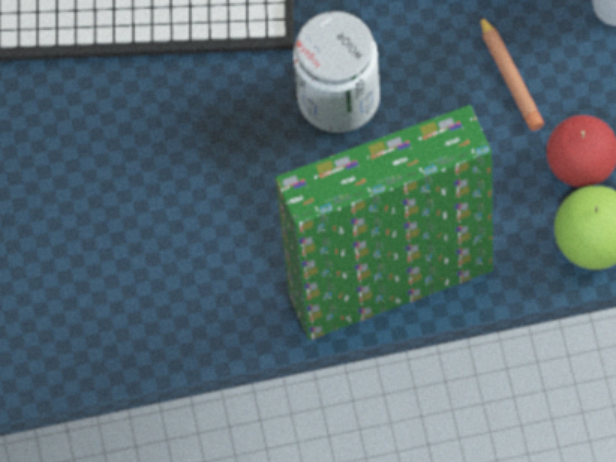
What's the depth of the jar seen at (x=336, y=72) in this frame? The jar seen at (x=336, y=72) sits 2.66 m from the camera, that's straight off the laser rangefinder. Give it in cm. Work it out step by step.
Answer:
Distance from the camera = 266.0 cm (given)
So the depth is 266.0 cm.
